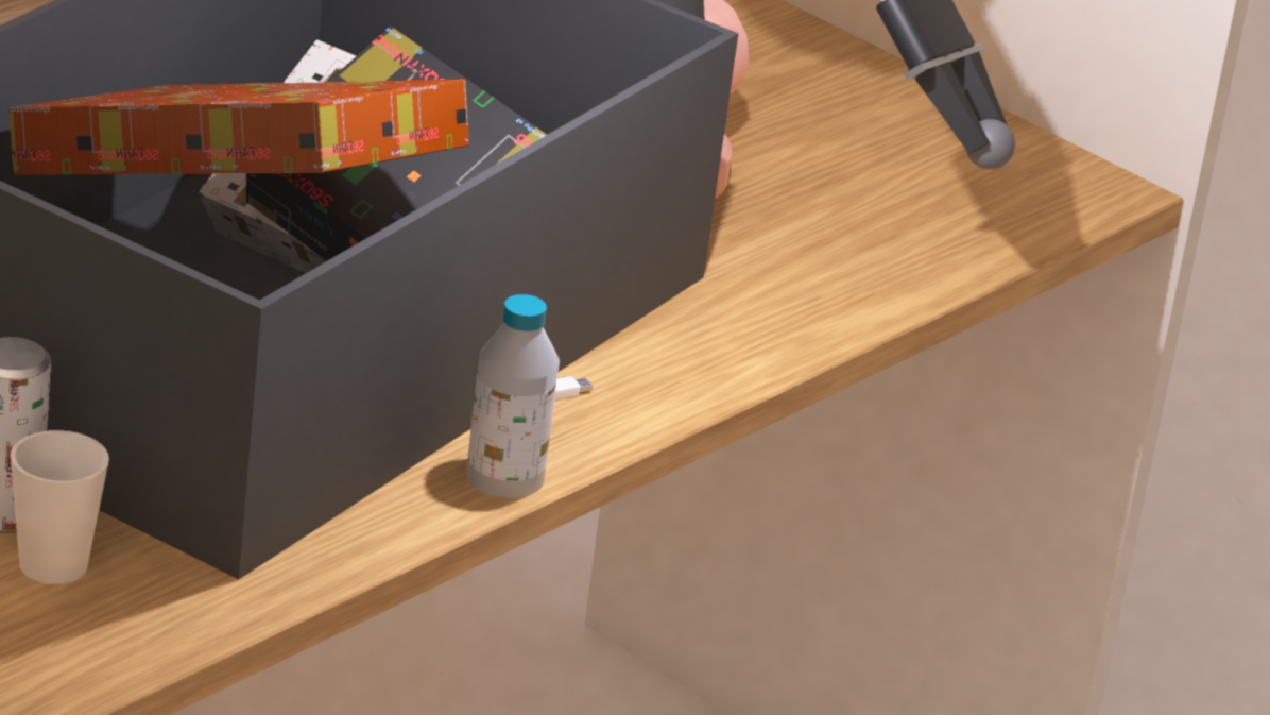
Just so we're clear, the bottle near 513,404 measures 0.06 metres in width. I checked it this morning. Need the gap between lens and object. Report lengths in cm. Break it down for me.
True size = 6.0 cm (from the question)
Edge pixels: (474, 391), (553, 401)
Apparent size = √((553 - 474)² + (401 - 391)²) = 80 px
Focal length ≈ 4260 px
Distance = focal length × true size / apparent size = 4260 × 6.0 / 80 = 319.5 cm
